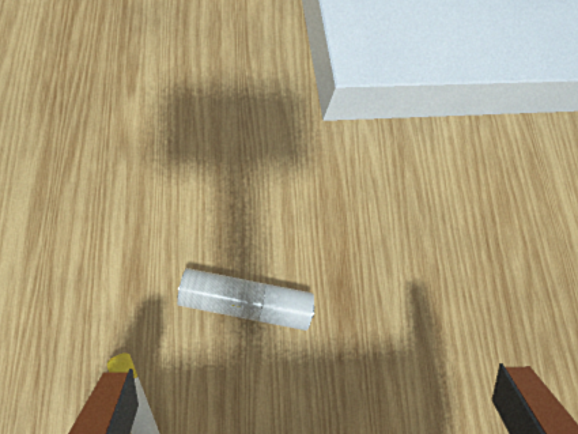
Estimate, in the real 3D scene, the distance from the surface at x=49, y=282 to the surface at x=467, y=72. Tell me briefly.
About 19.3 centimetres, straight-line.
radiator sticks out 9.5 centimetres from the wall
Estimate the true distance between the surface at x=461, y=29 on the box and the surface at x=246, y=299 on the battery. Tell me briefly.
Around 15.6 centimetres, point to point.
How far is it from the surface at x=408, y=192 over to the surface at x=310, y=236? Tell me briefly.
Just about 5 centimetres.
